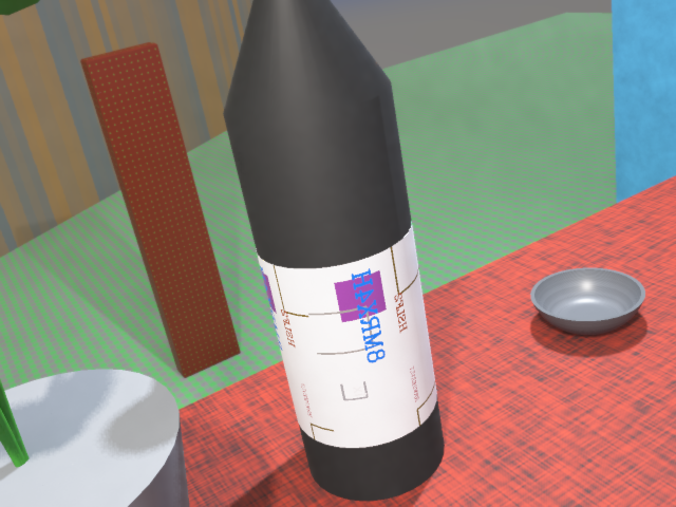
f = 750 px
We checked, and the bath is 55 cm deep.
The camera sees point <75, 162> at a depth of 360.5 cm.
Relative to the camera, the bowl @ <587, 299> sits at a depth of 59.6 cm.
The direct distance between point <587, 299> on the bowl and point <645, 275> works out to 6.8 cm.
